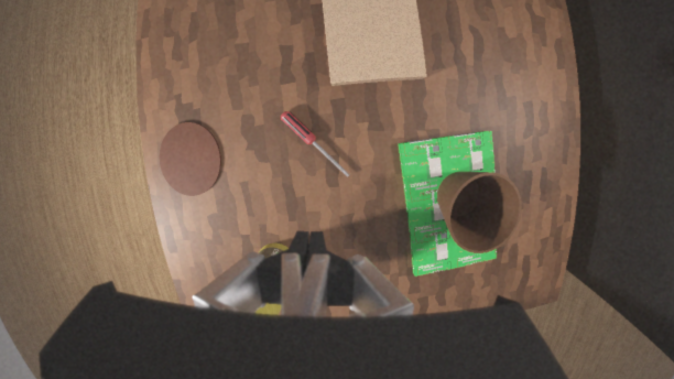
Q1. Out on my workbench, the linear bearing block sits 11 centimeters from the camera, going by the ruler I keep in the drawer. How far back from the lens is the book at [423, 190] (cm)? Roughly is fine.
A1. 35 centimeters.

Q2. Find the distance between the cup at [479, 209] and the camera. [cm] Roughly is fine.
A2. 34 centimeters.

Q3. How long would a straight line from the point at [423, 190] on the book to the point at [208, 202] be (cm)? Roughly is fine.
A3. 29 centimeters.

